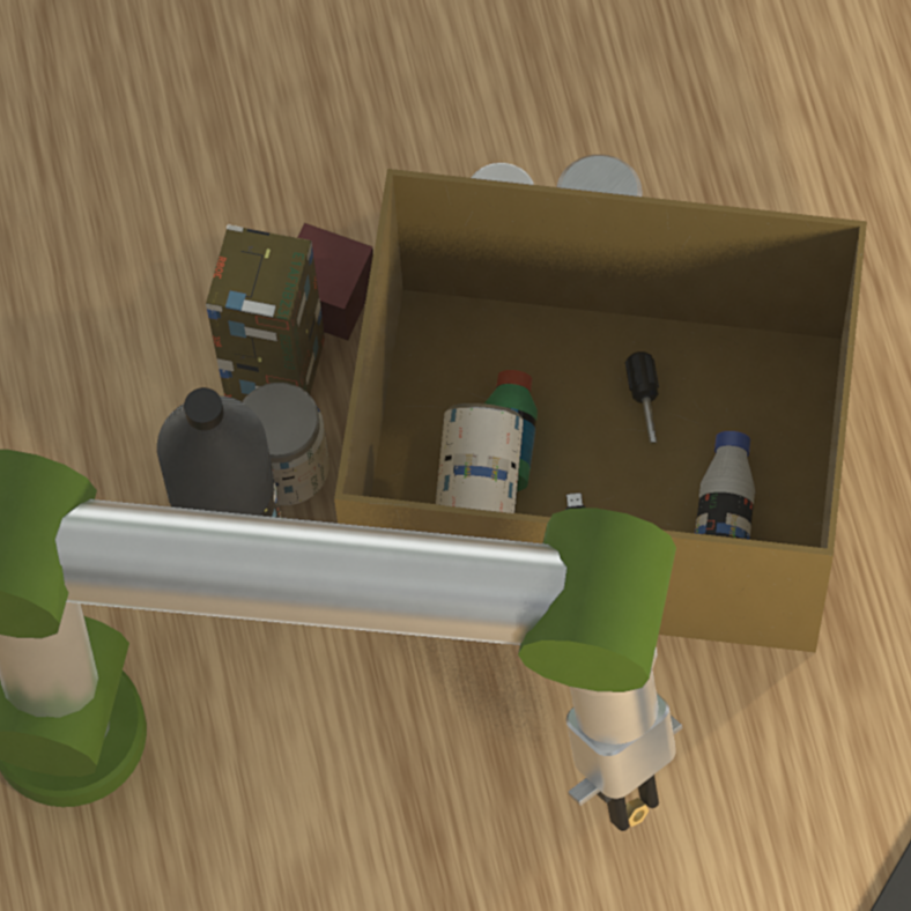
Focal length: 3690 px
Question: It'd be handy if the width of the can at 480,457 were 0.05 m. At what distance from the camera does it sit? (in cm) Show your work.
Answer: Physical size ≈ 6.6 cm
Endpoints: (440, 452), (519, 460)
Size in the image = √((519 − 440)² + (460 − 452)²) = 79 px
Depth = focal length × physical size ÷ size in the image = 3690 × 6.6 ÷ 79 = 308.3 cm
